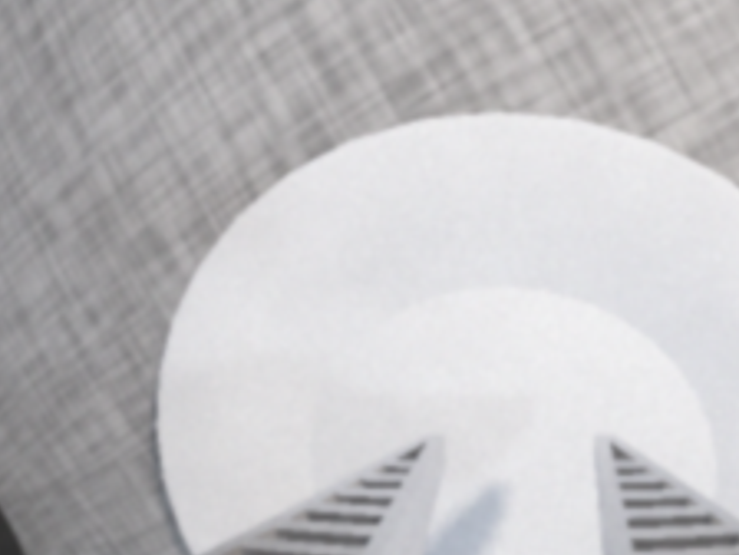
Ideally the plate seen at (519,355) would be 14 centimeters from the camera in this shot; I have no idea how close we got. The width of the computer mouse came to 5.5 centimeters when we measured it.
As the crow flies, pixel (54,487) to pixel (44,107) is 14.8 centimeters.
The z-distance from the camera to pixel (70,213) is 23 centimeters.
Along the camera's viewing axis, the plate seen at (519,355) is 19 centimeters out.
